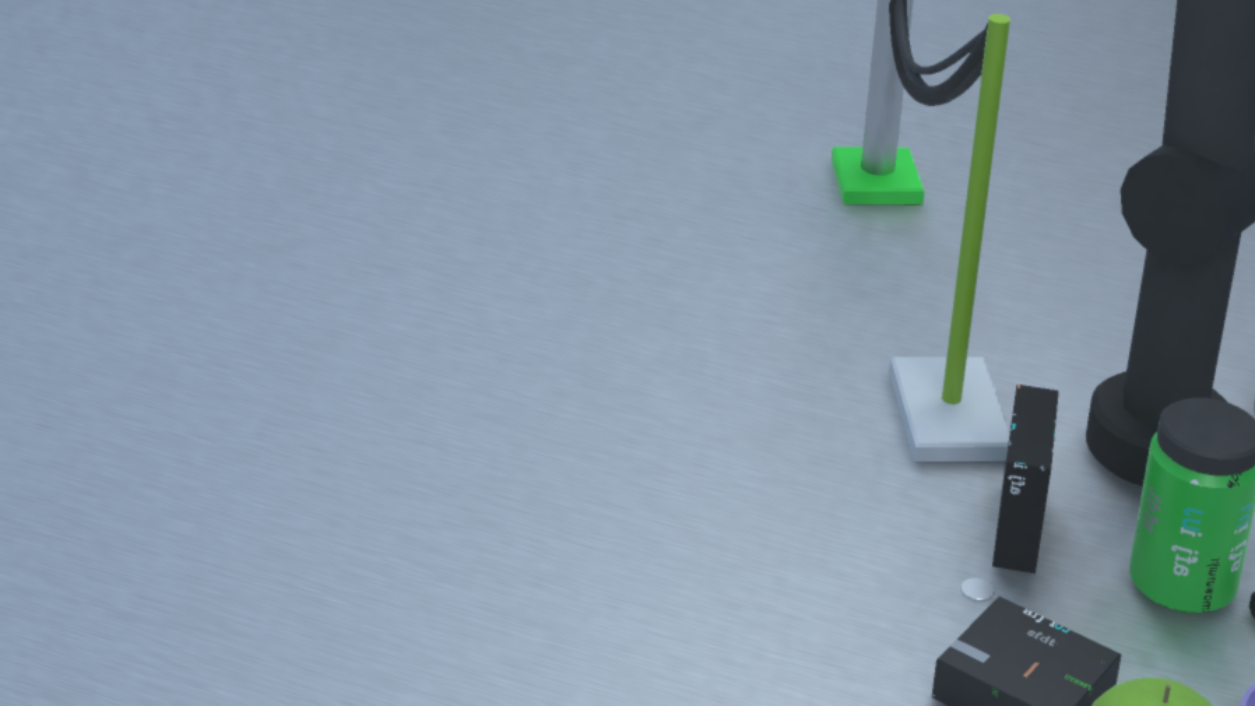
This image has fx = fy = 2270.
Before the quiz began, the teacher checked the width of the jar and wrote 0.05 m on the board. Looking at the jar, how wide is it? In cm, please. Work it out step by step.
Real size ~ 5.0 cm (your figure)
Answer: 5.0 cm
